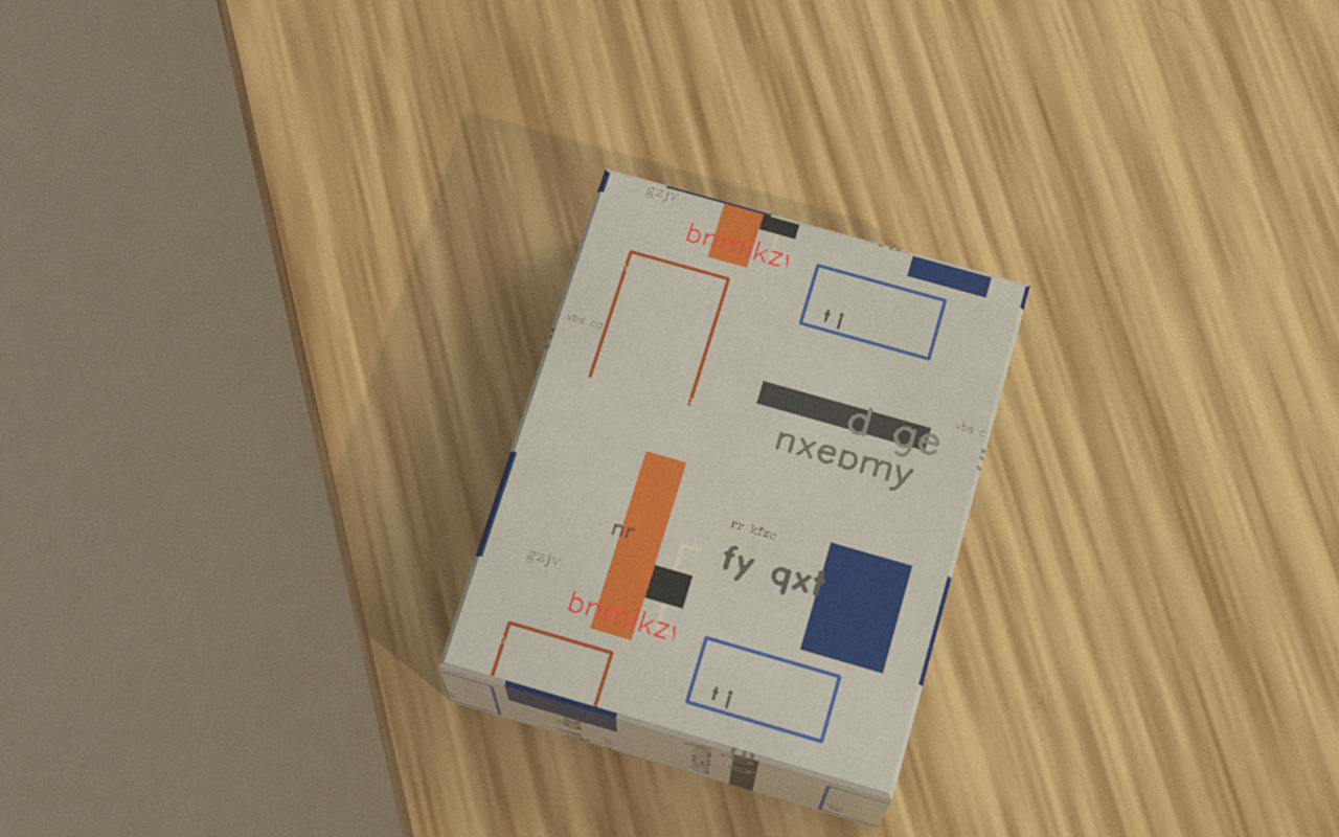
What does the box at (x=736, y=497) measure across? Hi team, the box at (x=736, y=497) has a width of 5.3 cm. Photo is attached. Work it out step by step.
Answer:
Physical size ≈ 5.3 cm (given)
Answer: 5.3 cm
